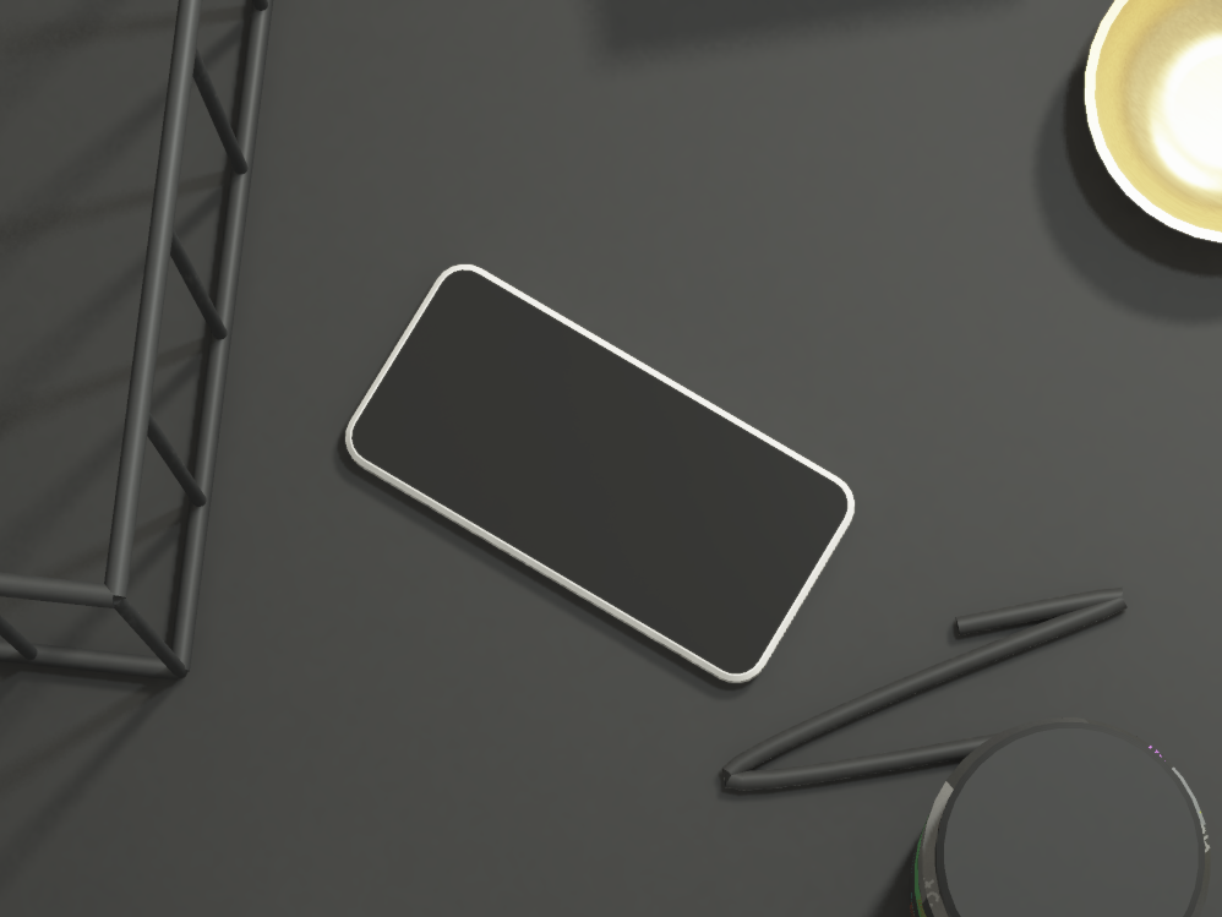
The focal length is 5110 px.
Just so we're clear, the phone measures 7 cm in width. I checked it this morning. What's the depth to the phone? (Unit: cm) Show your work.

Actual span = 7.0 cm (as stated)
Edge pixels: (541, 572), (658, 372)
Apparent span = √((658 − 541)² + (572 − 372)²) = 232 px
Depth = focal length × actual span ÷ apparent span = 5110 × 7.0 ÷ 232 = 154.2 cm
